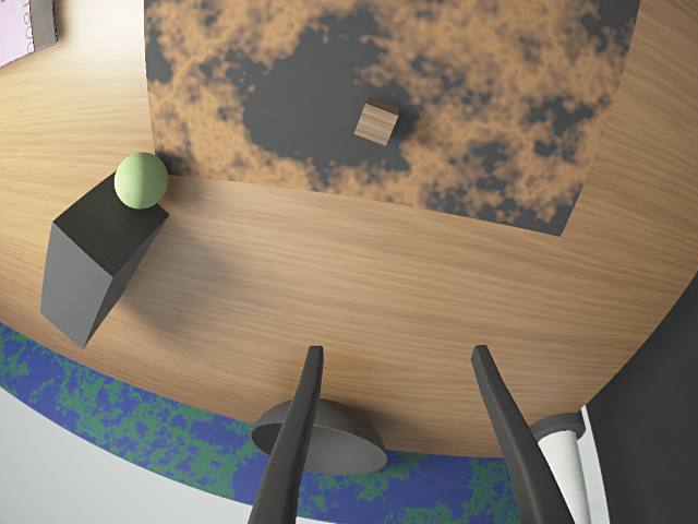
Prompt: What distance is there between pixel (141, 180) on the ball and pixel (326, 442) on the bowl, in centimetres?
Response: 41.9

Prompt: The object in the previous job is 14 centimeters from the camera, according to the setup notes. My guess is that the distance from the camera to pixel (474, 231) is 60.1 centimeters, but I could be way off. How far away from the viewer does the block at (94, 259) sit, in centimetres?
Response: 20.4

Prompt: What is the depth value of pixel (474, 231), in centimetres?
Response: 24.6

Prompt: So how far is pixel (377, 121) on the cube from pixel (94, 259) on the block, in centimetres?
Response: 20.9

